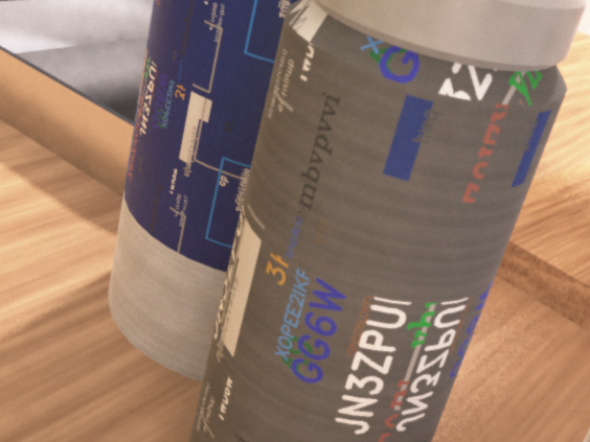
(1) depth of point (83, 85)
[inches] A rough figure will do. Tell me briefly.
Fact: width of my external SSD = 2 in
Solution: Somewhere near 18 in.
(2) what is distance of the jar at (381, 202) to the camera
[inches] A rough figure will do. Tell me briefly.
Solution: 7 in, roughly.
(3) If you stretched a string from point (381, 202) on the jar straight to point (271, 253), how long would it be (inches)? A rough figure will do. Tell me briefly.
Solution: About 1 in.
